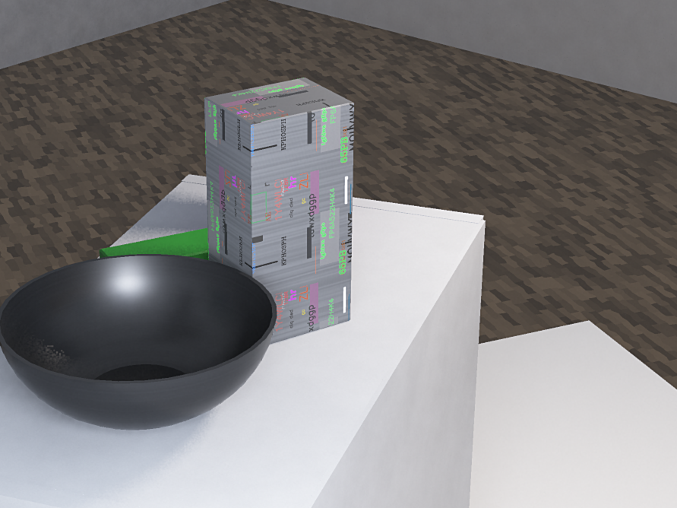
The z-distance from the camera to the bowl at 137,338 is 105.7 cm.
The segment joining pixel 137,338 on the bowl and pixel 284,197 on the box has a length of 14 cm.
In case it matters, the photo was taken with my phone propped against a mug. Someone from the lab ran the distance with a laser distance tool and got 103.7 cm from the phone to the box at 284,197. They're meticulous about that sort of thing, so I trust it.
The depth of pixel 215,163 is 105.5 cm.
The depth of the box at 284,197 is 103.7 cm.
